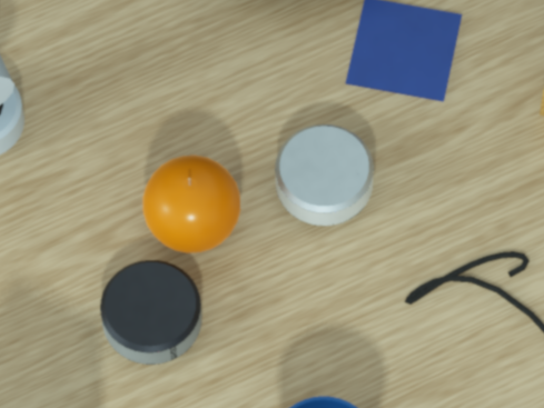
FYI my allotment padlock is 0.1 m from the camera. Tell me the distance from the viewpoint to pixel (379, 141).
2.4 m
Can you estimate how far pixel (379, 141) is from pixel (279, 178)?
0.1 m
